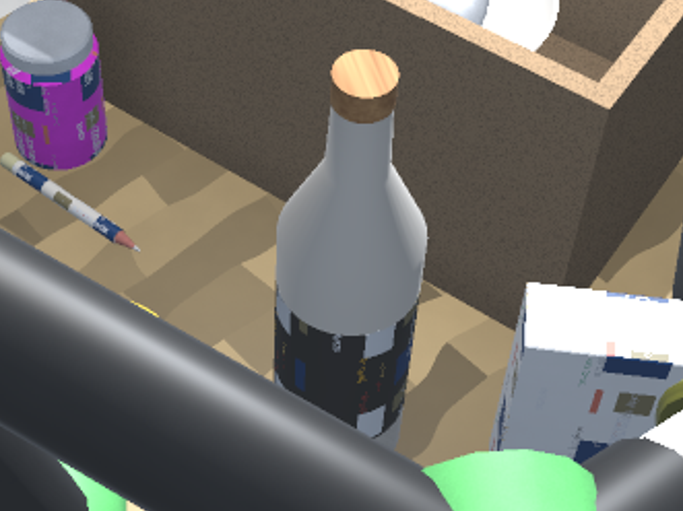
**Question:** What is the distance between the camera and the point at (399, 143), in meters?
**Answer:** 0.888 m

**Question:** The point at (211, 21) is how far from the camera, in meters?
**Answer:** 0.915 m

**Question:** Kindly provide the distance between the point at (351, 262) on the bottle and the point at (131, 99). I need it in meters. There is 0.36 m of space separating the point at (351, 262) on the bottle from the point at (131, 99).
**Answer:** 0.36 m

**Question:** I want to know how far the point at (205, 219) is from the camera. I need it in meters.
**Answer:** 0.991 m

